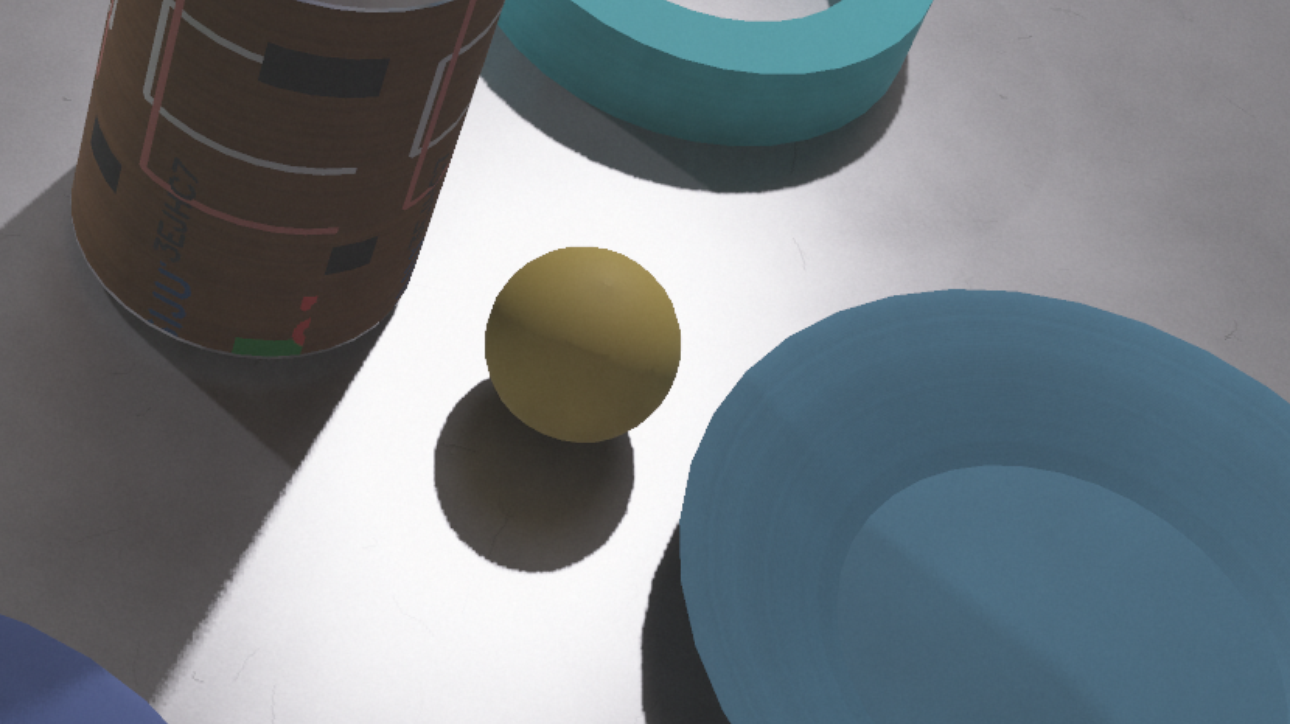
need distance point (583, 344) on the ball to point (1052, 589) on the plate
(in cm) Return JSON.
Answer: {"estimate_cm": 11.2}
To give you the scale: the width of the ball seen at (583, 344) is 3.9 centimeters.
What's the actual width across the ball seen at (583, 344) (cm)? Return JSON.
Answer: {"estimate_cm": 3.9}
